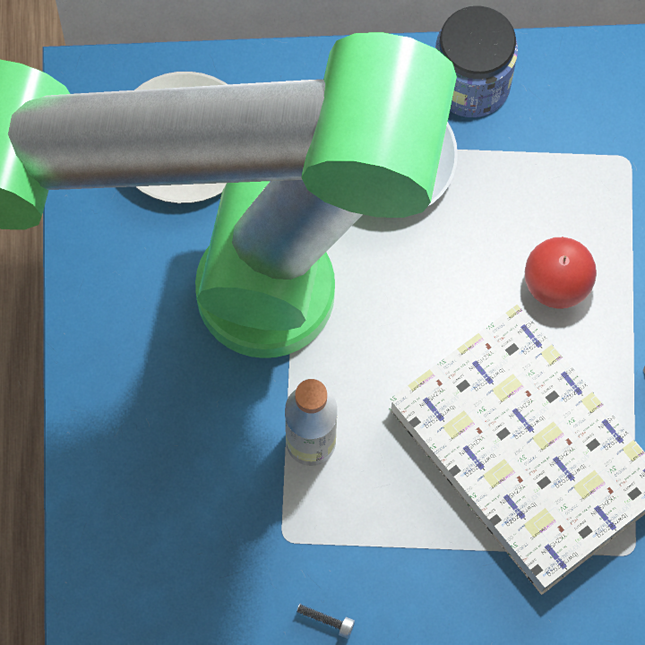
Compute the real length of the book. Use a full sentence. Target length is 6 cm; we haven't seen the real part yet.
The true length of the book, not its pixel size, is 24 cm.
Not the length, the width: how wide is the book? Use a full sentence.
The span of the book from edge to edge is 17 cm.
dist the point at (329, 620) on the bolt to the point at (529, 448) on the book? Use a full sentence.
The point at (329, 620) on the bolt and the point at (529, 448) on the book are 26 cm apart.
